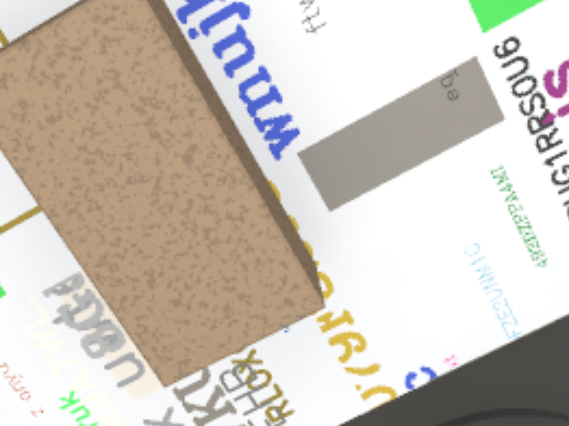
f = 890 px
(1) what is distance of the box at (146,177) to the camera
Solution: 17.9 centimeters.
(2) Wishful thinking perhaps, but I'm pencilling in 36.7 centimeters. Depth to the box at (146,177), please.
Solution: 17.9 centimeters.
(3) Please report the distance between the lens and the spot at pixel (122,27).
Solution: 16.8 centimeters.
